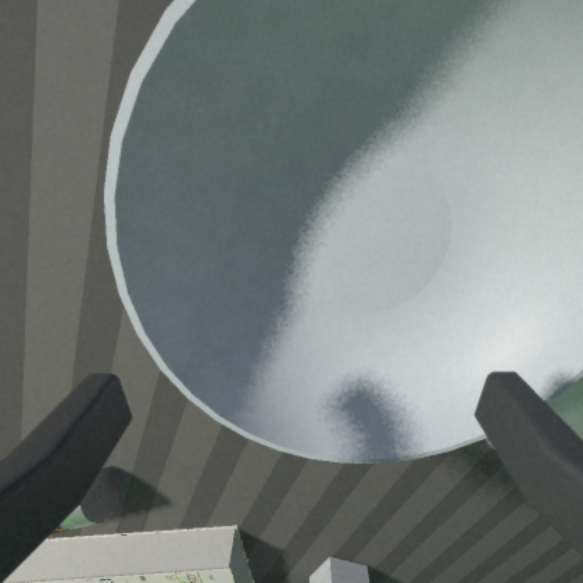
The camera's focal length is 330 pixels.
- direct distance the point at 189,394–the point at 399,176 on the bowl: 128 mm.
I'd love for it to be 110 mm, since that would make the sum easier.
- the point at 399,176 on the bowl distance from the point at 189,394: 128 mm.
